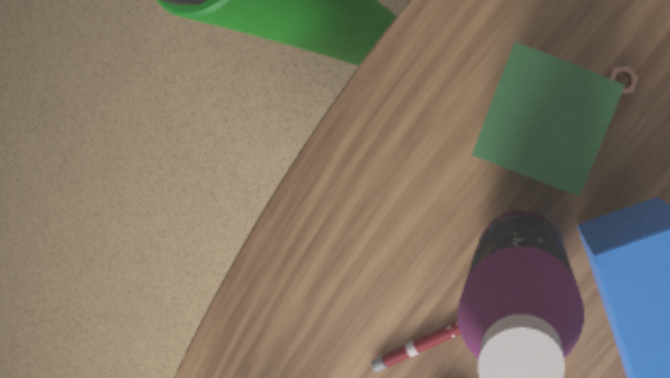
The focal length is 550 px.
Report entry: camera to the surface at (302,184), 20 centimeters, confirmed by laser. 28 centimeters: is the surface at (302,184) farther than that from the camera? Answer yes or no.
No
